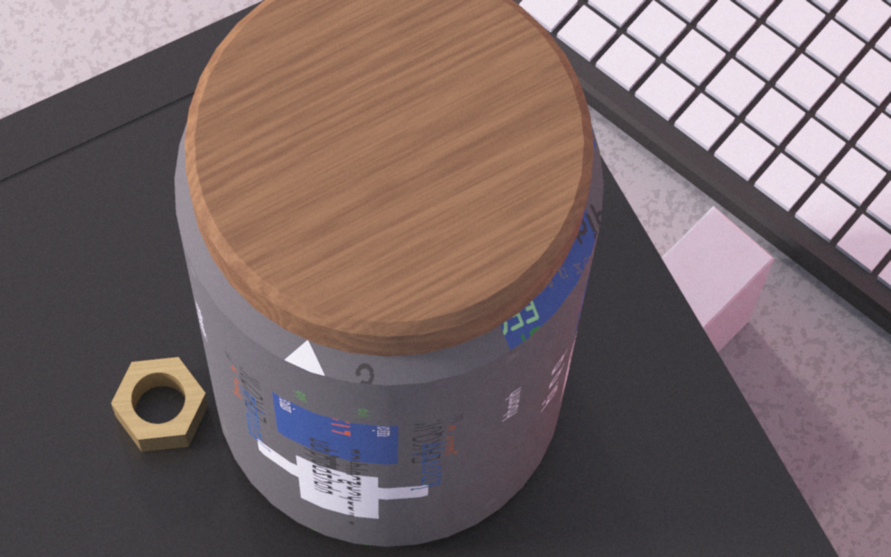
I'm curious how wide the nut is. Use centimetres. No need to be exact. about 2cm
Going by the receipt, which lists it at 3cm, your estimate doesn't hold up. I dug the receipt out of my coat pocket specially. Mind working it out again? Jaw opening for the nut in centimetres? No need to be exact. 3cm
